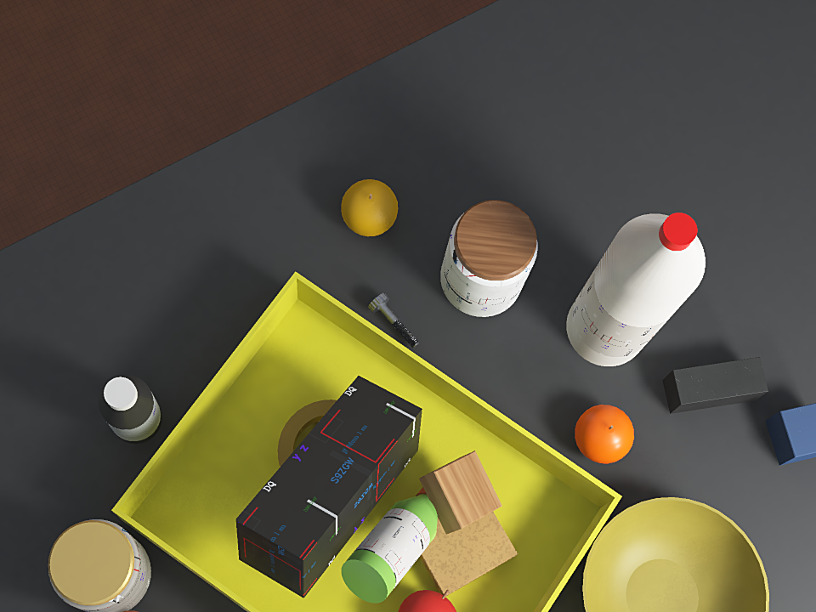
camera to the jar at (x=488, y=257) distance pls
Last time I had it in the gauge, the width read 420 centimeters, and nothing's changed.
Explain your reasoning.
420 centimeters can't be right, so I'll go by the picture.
Physical size ~ 8.5 cm
Endpoints: (448, 245), (529, 272)
Size in the image = sqrt((529 - 448)**2 + (272 - 245)**2) = 85 px
Focal length ~ 1330 px
Distance = focal length * physical size / size in the image = 1330 * 8.5 / 85 = 133.0 cm
